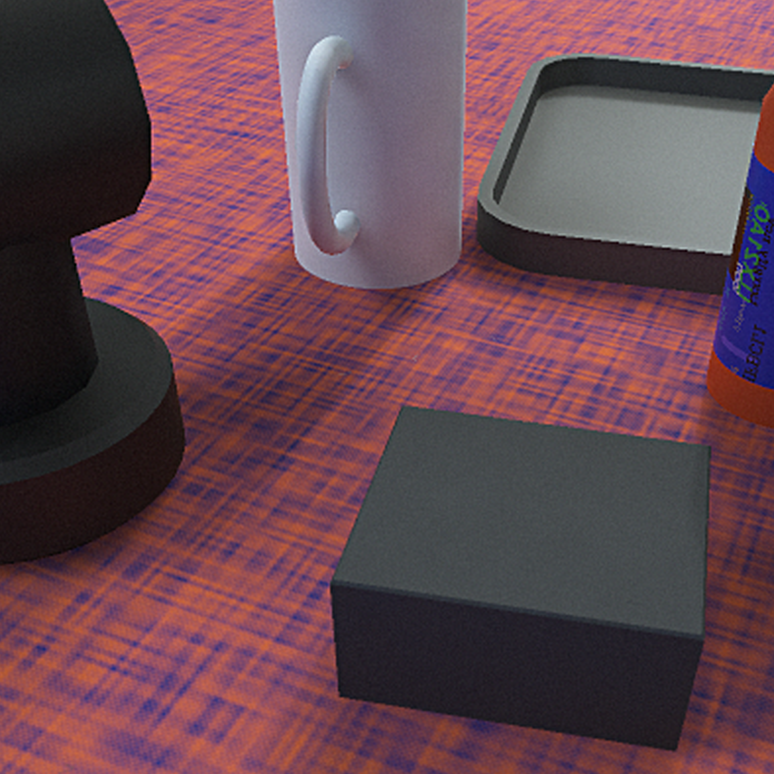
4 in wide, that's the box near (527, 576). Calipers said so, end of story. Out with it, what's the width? 4 in wide.
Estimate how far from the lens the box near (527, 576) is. 12 in from the camera.
